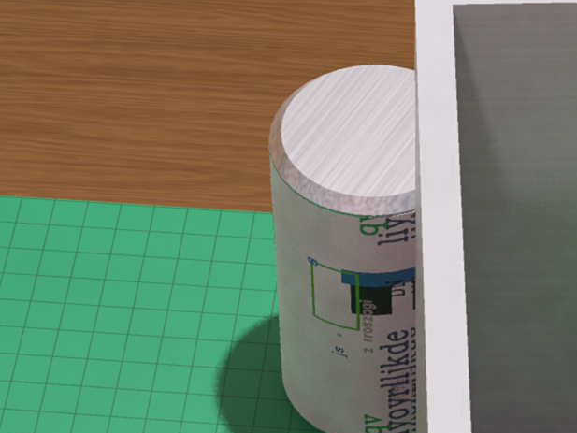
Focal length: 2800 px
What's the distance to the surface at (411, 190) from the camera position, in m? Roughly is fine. 0.86 m
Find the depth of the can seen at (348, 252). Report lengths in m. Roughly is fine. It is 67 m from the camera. It looks closer to 0.87 m, so I'd double-check that 67 m.
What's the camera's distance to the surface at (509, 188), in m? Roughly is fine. 0.83 m
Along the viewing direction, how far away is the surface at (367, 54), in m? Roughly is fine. 2.07 m
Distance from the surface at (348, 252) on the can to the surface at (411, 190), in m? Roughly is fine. 0.03 m
